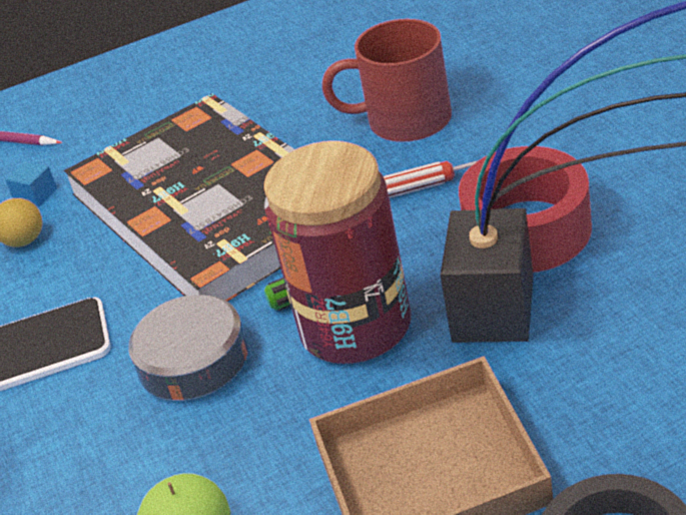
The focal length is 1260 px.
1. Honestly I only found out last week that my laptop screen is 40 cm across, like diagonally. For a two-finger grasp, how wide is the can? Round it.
8 cm.
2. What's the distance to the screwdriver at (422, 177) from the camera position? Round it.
110 cm.
